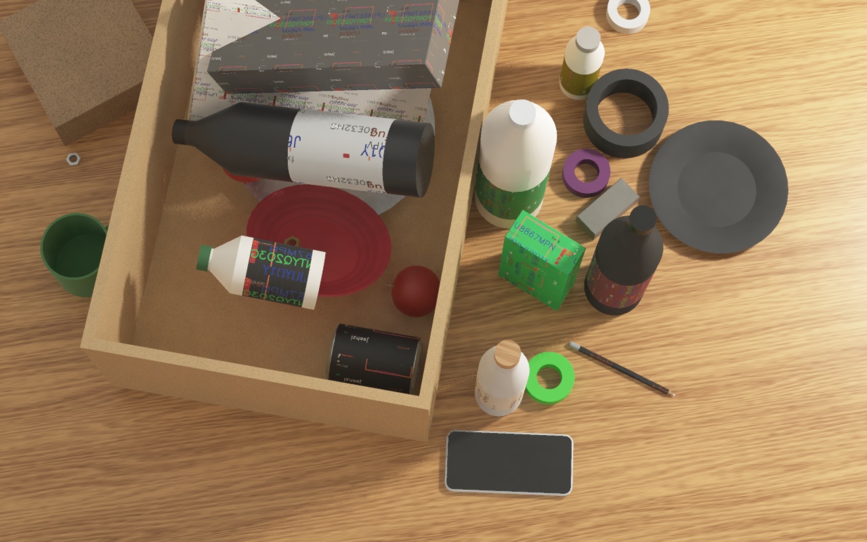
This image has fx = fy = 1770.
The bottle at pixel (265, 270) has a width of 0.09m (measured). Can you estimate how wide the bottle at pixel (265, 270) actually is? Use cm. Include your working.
Real span = 9.0 cm (your figure)
There's nothing to calculate: the width is 9.0 cm.
